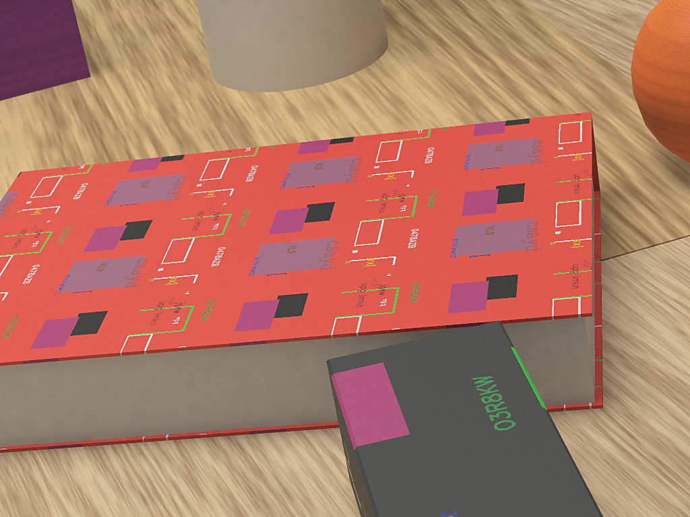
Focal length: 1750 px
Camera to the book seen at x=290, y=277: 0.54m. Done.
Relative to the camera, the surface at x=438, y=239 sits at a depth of 0.55m.
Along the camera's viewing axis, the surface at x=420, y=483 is 0.41m out.
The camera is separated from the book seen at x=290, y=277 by 0.54m.
